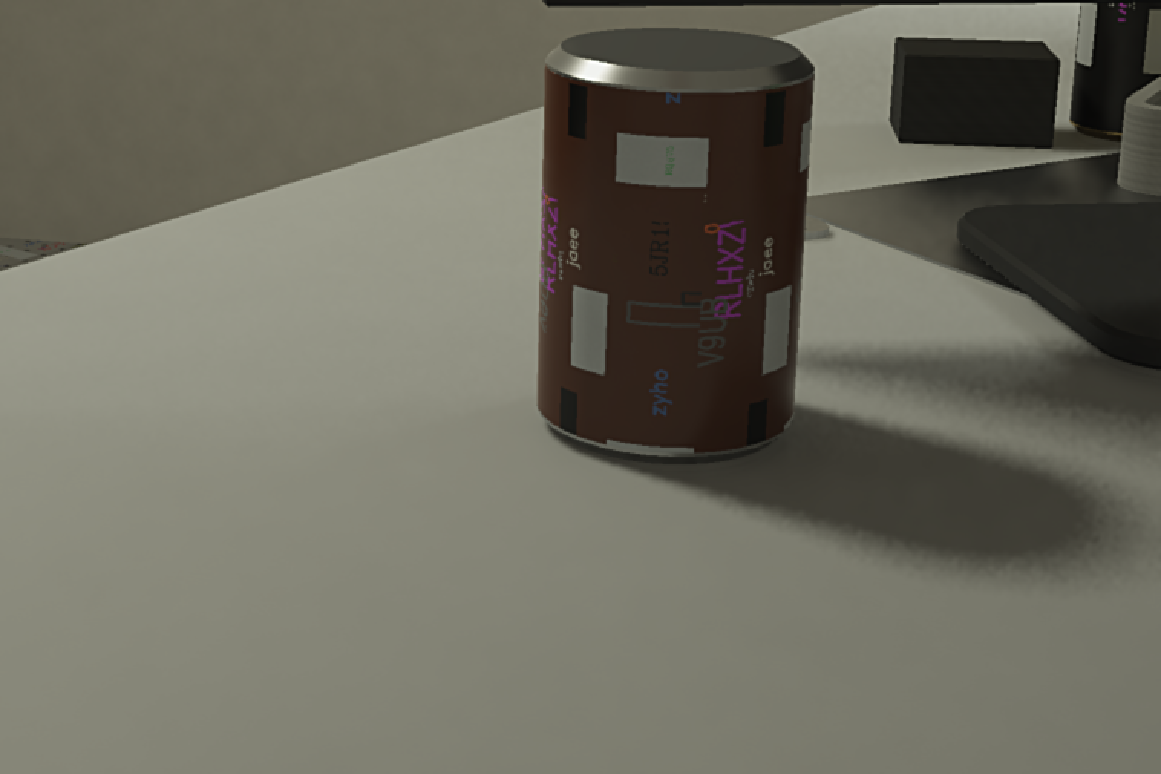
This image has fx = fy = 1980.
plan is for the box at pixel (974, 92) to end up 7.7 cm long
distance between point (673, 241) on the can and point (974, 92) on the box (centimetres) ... 43.7
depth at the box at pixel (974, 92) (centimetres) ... 91.5
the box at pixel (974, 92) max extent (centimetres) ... 7.3
